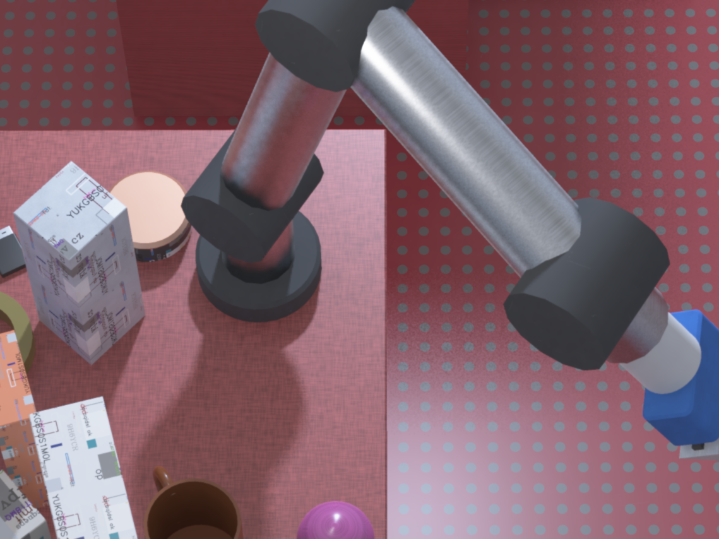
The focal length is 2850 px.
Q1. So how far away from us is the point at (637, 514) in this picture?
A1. It's roughly 3.53 m from the lens.

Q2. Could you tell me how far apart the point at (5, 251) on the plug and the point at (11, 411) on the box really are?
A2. About 0.31 m, straight-line.

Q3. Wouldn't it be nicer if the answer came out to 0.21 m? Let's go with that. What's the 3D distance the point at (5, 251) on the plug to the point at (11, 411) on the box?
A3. approx 0.31 m

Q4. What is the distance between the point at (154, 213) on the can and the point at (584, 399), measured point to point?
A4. It comes to 1.05 m.

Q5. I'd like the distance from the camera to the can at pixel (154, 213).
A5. Roughly 2.7 m from the viewpoint.

